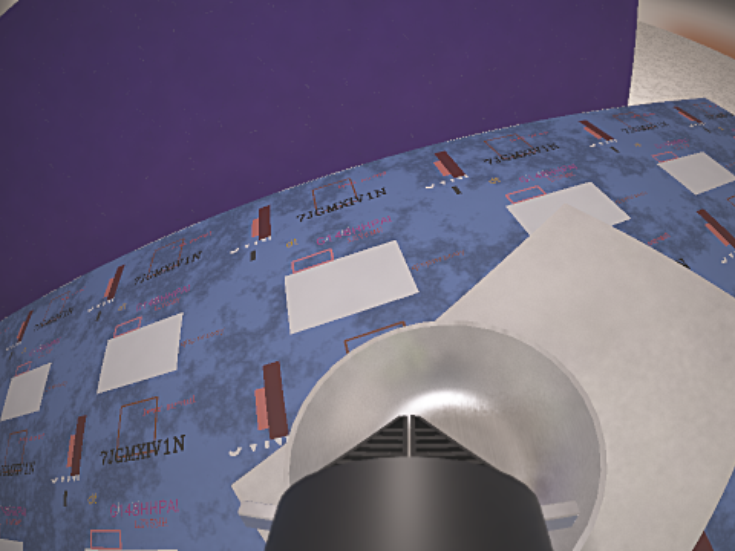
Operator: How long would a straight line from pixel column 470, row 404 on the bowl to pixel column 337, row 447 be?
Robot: 75 millimetres
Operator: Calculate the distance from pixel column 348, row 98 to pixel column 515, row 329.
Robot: 443 millimetres
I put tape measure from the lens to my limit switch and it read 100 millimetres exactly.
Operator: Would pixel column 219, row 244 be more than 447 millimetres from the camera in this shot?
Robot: no
